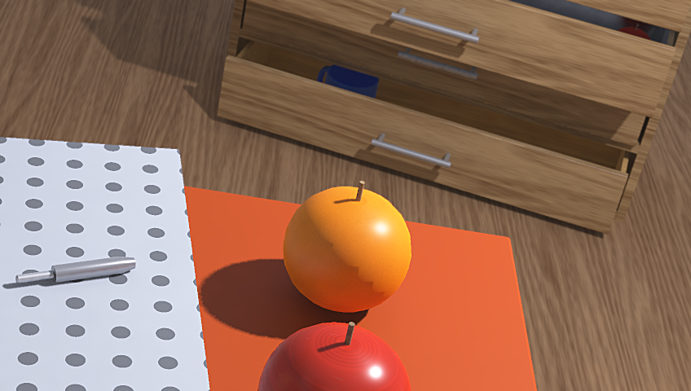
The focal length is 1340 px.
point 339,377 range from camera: 21 inches
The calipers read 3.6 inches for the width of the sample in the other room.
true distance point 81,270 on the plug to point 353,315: 5.3 inches
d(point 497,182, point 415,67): 9 inches
